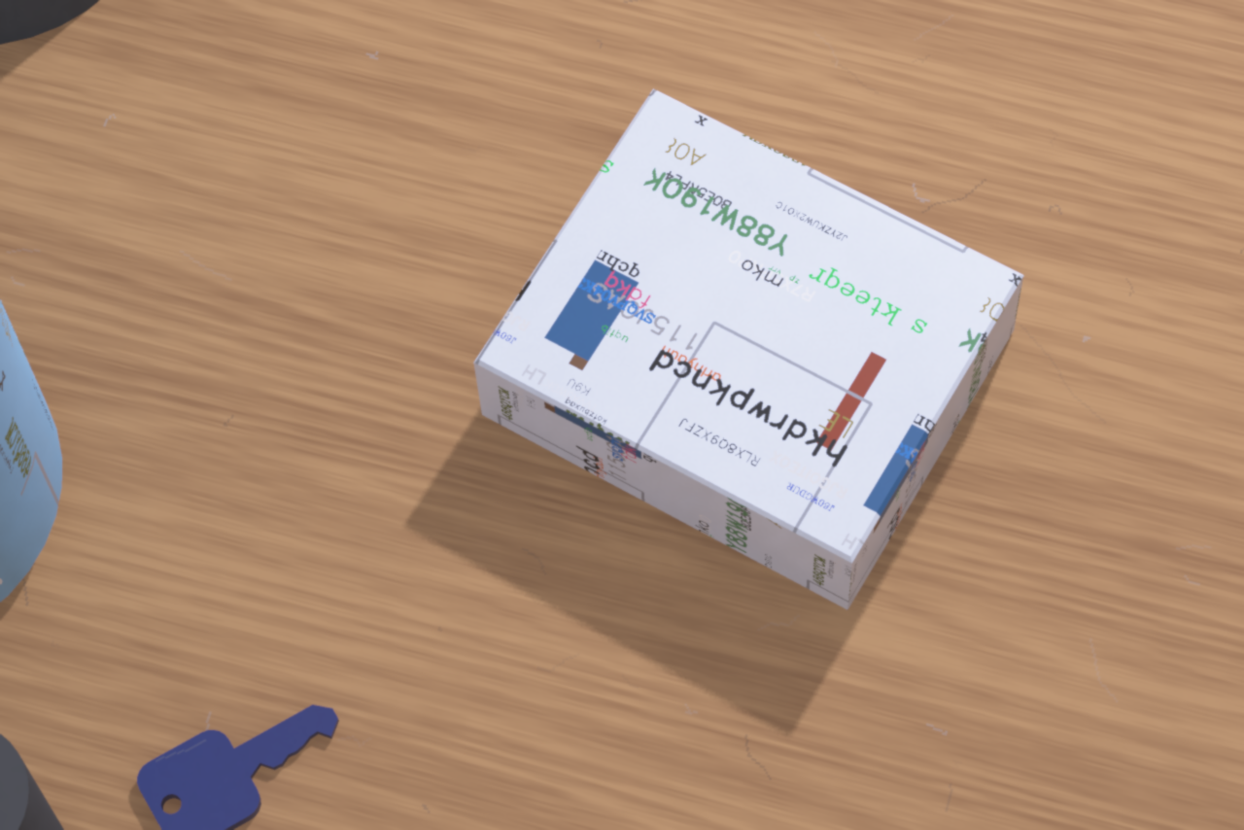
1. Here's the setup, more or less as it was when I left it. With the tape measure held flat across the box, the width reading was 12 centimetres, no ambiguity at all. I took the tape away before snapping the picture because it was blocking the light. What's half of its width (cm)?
6 centimetres
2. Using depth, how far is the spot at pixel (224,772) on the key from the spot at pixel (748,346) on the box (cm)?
18 centimetres
